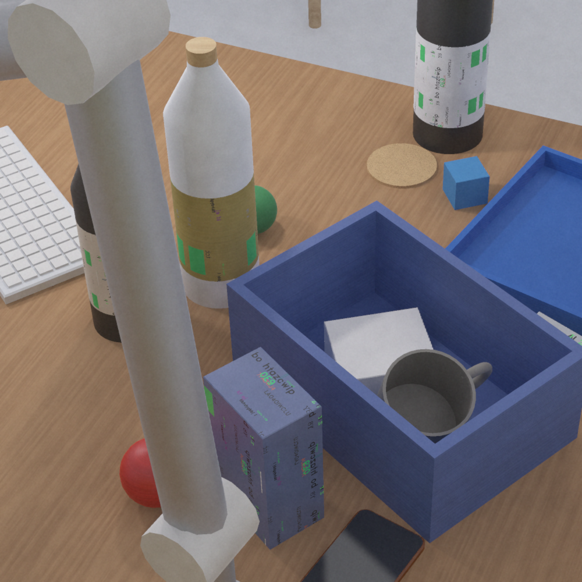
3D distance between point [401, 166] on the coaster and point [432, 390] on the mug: 0.42 m.
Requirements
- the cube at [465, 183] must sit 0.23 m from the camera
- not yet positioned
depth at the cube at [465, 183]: 1.64 m.
